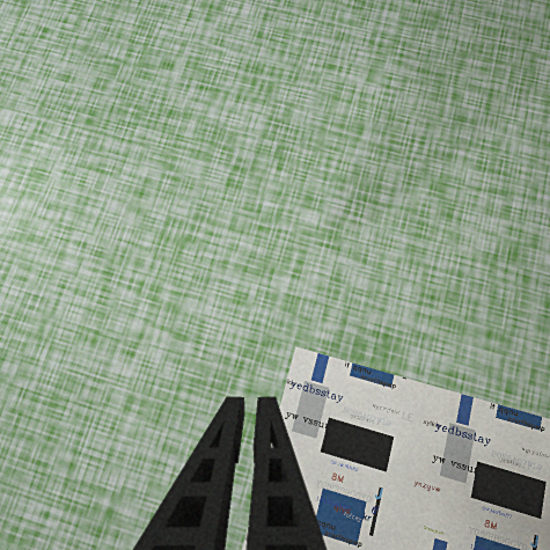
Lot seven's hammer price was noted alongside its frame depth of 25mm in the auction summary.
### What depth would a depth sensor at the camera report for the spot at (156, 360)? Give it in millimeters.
169mm

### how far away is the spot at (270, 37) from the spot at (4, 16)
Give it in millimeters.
138mm

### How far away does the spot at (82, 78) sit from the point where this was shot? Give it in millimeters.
192mm

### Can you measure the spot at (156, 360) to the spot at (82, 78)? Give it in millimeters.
143mm

